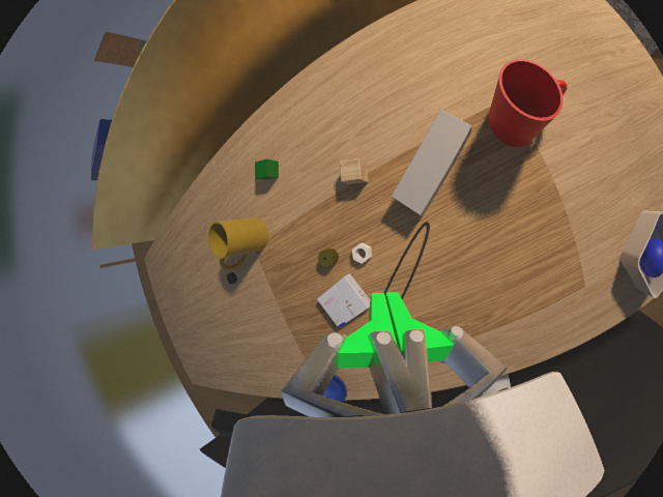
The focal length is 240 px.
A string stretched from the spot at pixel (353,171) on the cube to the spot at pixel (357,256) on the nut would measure 127 millimetres.
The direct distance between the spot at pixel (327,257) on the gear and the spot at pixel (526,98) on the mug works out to 375 millimetres.
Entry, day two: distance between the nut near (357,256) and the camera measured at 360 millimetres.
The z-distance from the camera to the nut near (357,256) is 360 millimetres.
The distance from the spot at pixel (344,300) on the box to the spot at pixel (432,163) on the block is 238 millimetres.
